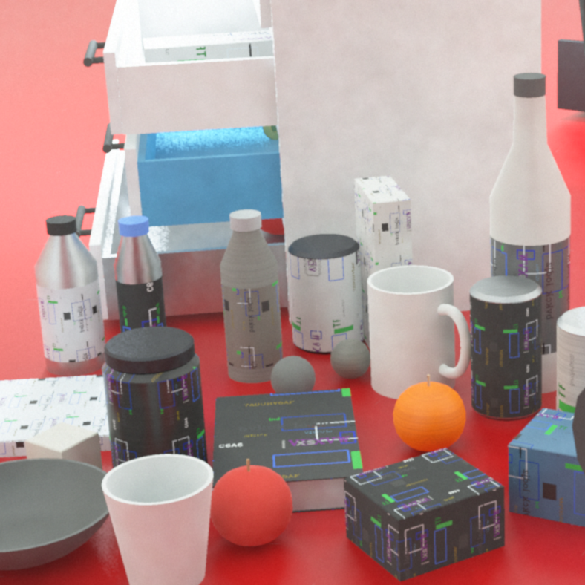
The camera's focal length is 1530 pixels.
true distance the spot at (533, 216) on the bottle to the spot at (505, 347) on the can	12.5 cm
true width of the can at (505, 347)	6.4 cm
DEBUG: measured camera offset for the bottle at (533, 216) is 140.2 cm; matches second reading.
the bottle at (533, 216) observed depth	140.2 cm
